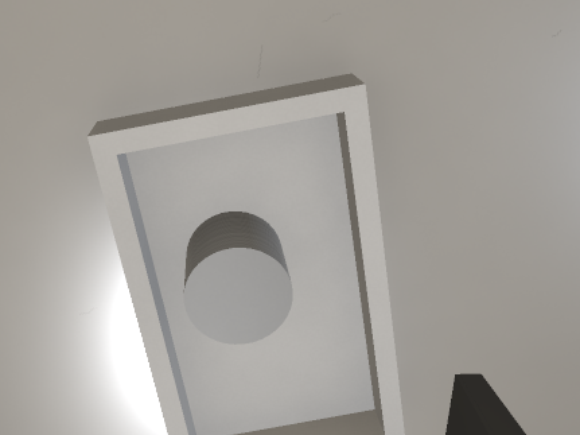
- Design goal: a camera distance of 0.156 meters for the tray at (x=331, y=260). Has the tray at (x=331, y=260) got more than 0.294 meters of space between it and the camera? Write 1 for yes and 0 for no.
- 0
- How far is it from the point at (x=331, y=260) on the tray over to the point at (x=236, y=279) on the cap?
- It comes to 0.039 meters.
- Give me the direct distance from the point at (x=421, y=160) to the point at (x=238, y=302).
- I get 0.066 meters.
